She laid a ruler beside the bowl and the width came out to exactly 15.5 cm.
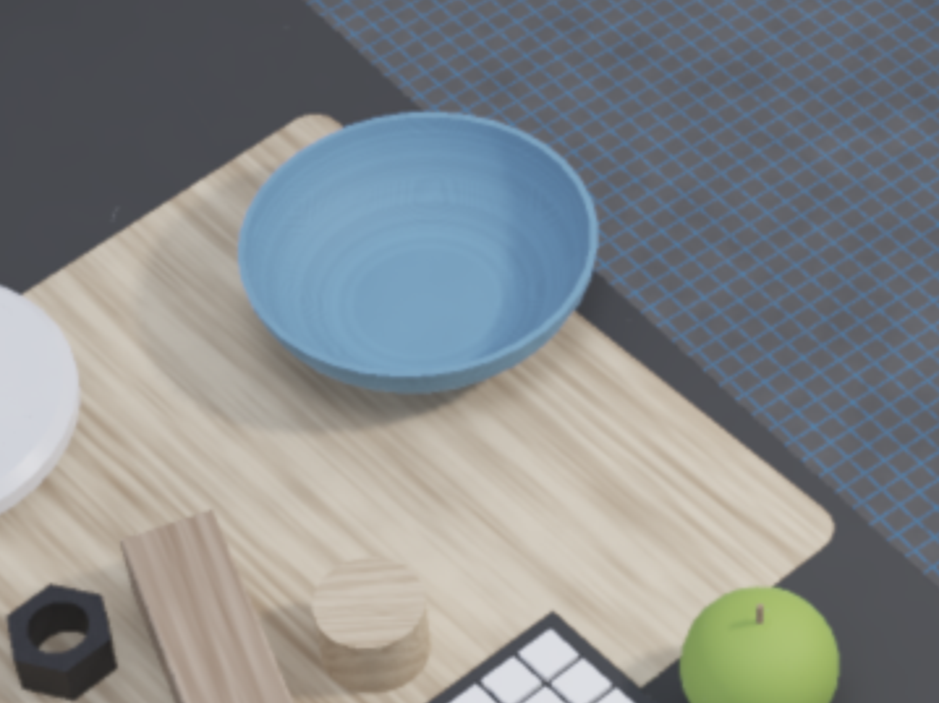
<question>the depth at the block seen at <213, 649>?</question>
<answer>122.6 cm</answer>
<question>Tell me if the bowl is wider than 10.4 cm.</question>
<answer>yep</answer>
